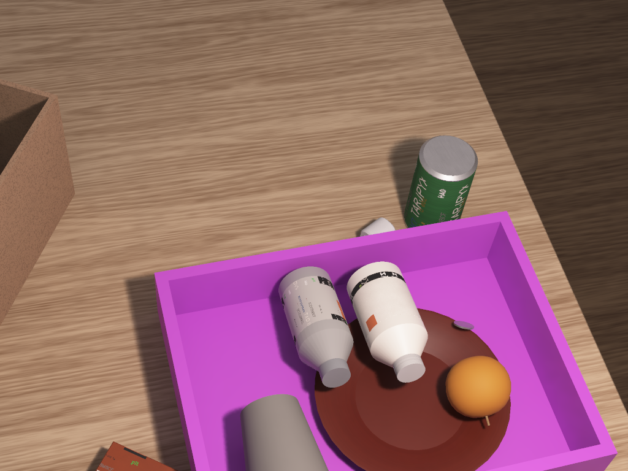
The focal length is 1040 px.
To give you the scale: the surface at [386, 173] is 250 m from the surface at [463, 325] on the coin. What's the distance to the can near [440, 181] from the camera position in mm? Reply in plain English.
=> Estimated at 1137 mm.
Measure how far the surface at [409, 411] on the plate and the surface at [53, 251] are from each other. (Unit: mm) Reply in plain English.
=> About 441 mm, straight-line.
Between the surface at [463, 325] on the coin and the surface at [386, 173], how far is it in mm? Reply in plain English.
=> It looks closer to 246 mm, so I'd double-check that 250 m.
